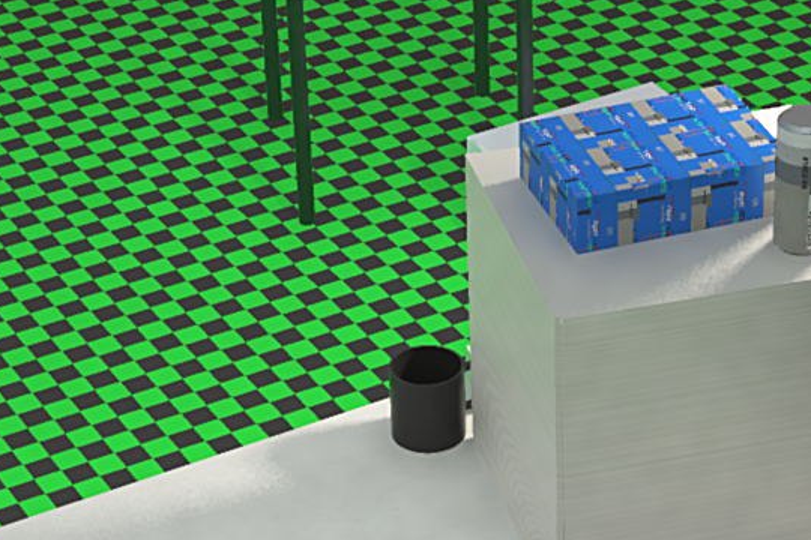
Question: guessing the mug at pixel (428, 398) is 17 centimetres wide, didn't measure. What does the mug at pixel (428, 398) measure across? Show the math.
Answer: Distance ≈ 307.0 cm
Endpoints: (391, 399), (470, 399)
Size in pixels = 470 - 391 = 79 px
Focal length ≈ 3000 px
Physical size = distance * size in pixels / focal length = 307.0 * 79 / 3000 = 8.1 cm
